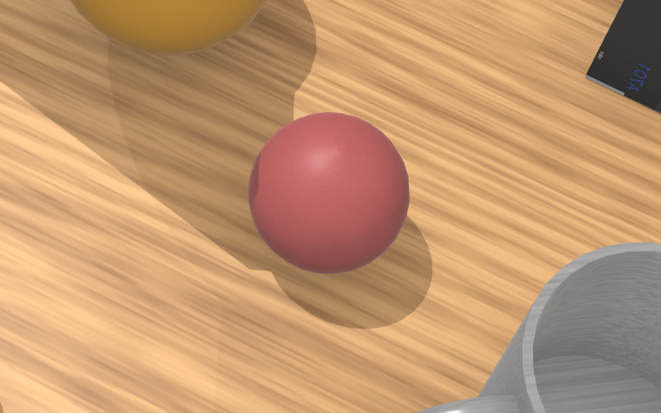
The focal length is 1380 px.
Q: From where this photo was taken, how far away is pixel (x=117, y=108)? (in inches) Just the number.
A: 19.5
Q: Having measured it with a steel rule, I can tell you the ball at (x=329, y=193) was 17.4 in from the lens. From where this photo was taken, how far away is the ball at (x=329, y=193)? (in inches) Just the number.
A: 17.4
